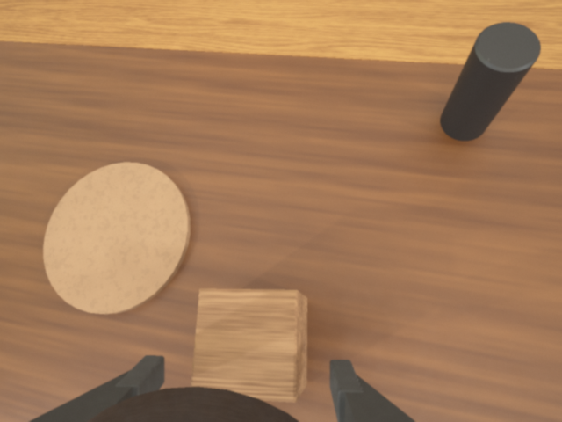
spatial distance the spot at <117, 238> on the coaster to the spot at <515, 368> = 207 millimeters.
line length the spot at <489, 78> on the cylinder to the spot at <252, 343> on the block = 140 millimeters.
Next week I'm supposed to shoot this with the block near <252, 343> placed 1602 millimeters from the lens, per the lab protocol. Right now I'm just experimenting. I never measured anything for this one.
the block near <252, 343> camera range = 140 millimeters.
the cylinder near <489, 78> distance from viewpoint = 148 millimeters.
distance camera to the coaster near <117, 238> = 207 millimeters.
